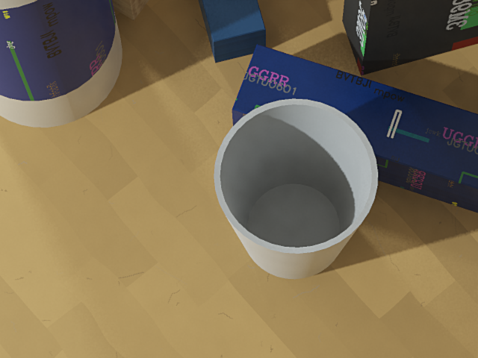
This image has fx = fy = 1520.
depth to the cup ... 33.1 in.
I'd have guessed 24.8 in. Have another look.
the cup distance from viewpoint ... 33.1 in.
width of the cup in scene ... 3.2 in.
